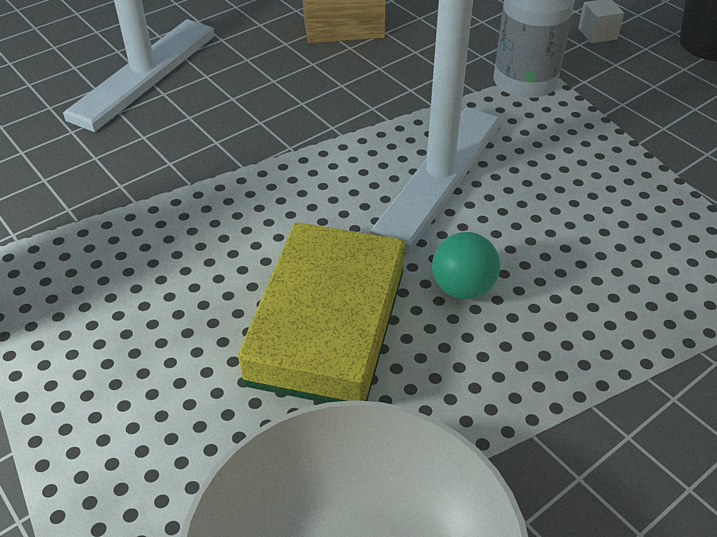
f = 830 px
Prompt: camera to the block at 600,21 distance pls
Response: I'd say 28.6 inches.

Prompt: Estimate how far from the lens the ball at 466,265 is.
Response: That's 19.7 inches.

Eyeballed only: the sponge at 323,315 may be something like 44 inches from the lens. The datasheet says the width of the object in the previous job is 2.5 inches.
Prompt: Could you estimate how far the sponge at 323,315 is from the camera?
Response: It's about 19.1 inches away.

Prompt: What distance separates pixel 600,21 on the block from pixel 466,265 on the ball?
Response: The distance is about 13.6 inches.

